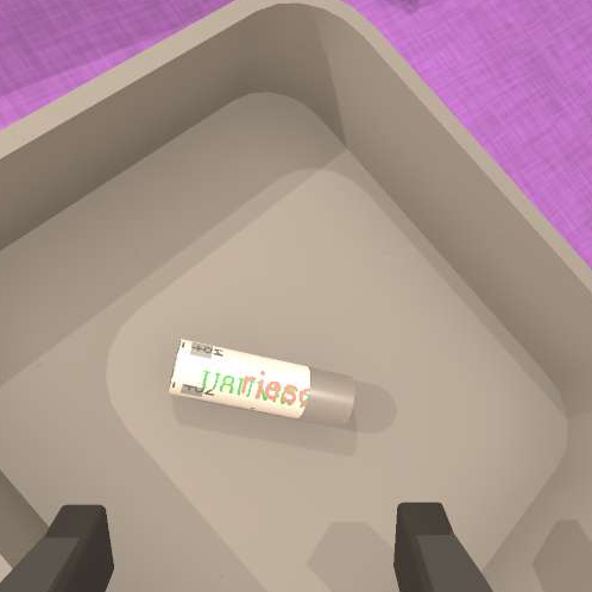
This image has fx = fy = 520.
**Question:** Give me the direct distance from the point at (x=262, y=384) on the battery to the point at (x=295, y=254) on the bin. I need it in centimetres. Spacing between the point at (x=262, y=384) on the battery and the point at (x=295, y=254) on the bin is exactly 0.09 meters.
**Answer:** 9

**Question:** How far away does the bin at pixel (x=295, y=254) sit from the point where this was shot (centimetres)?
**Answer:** 31.7

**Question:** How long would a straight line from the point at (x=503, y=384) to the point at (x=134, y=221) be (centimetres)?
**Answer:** 24.9

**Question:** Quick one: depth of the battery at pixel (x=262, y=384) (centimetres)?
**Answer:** 26.3

